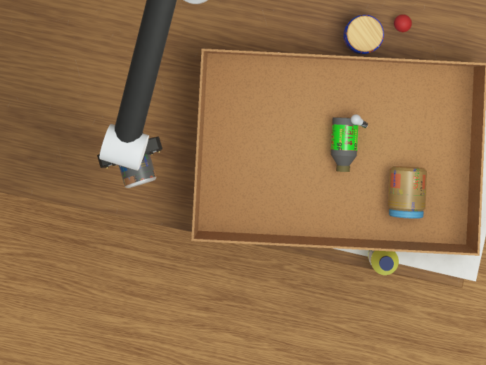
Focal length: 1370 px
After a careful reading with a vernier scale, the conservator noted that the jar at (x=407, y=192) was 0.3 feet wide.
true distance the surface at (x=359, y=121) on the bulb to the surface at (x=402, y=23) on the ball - 0.9 feet.
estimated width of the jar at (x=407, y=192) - 0.3 feet.
